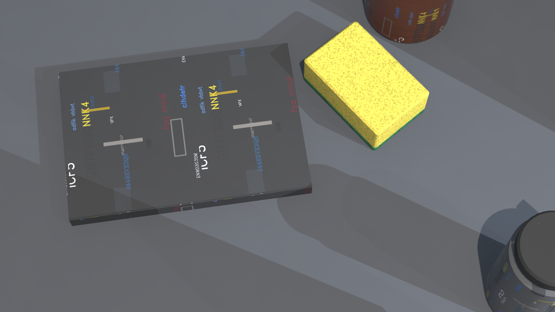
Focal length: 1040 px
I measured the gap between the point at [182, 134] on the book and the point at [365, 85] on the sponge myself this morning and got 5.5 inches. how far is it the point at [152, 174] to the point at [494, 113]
10.3 inches.
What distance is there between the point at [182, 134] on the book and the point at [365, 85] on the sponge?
5.5 inches.
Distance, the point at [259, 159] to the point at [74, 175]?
5.3 inches.
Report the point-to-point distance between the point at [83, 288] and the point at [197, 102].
6.3 inches.
